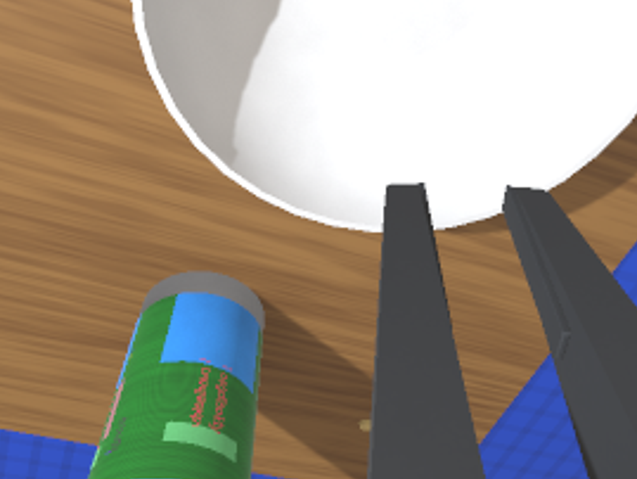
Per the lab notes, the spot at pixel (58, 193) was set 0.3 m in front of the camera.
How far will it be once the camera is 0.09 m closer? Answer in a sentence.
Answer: That comes to 0.21 m.
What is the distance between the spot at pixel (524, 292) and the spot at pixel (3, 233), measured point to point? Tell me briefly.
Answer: Straight line: 0.272 m.
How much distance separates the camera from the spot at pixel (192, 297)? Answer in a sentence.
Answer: The camera is 0.319 m from the spot at pixel (192, 297).
